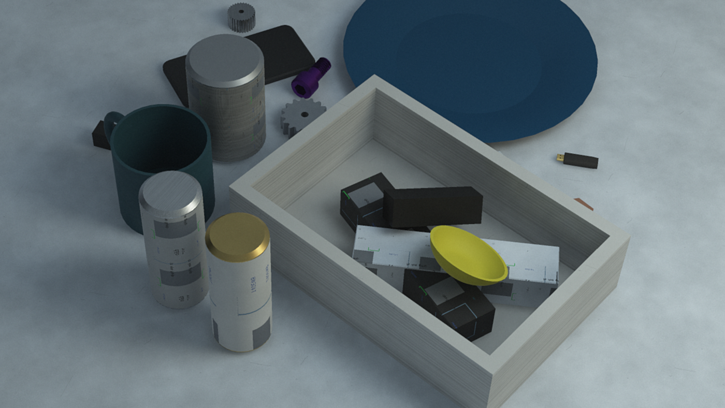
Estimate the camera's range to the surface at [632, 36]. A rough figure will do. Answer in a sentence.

Its depth is about 150 centimetres.

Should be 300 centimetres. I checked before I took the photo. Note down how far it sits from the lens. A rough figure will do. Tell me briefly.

300 centimetres.

